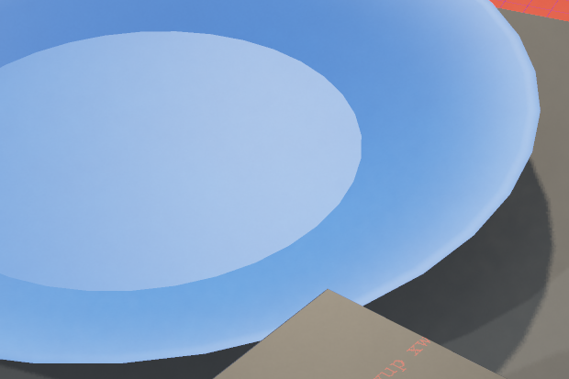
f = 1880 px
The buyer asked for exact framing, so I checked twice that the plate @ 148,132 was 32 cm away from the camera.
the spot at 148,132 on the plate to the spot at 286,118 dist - 2.4 cm.
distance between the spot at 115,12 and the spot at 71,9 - 0.8 cm.
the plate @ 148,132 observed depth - 32 cm.
